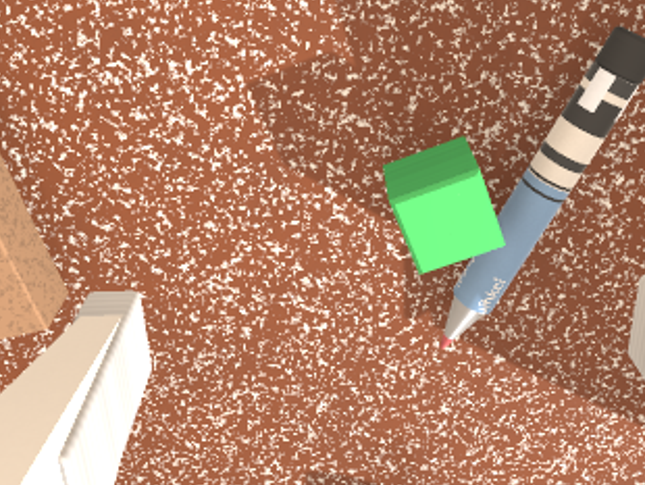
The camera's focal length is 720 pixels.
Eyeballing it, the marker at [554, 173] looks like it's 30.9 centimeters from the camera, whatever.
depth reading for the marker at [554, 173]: 23.4 centimeters
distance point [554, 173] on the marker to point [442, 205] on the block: 4.2 centimeters
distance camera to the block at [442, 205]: 22.4 centimeters
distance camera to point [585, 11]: 22.2 centimeters
